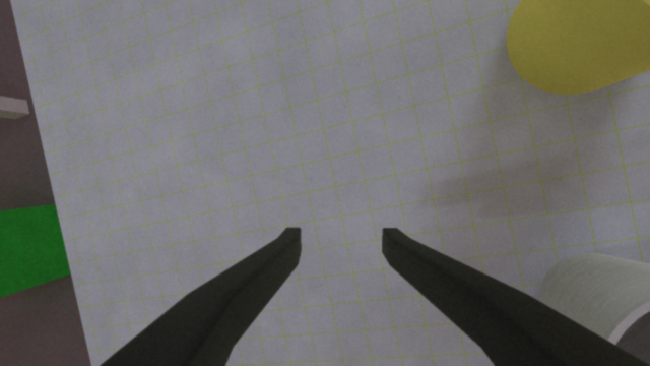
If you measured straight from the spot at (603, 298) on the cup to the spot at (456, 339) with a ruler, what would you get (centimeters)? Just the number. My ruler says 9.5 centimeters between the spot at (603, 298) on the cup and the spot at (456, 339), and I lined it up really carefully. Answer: 9.5
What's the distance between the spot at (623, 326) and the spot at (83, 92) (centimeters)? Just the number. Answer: 37.9
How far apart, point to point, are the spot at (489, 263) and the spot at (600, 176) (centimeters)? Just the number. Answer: 8.1
